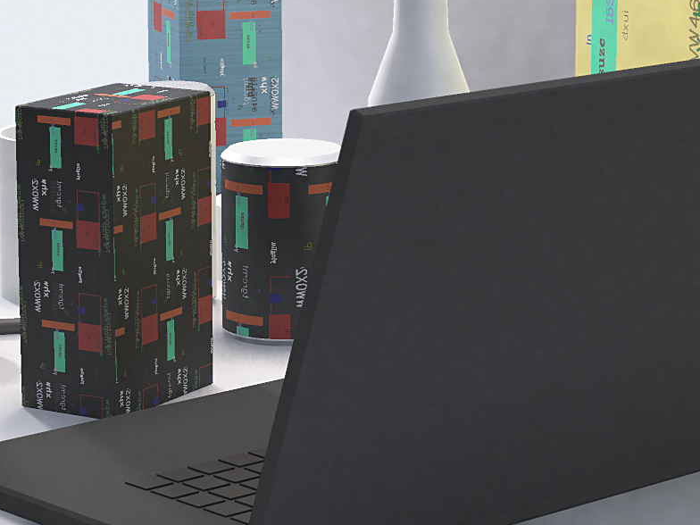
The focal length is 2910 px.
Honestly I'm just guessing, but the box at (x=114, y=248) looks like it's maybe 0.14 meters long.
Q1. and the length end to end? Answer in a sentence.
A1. It measures roughly 0.18 meters.

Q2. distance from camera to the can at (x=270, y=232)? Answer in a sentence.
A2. The camera is 1.66 meters from the can at (x=270, y=232).

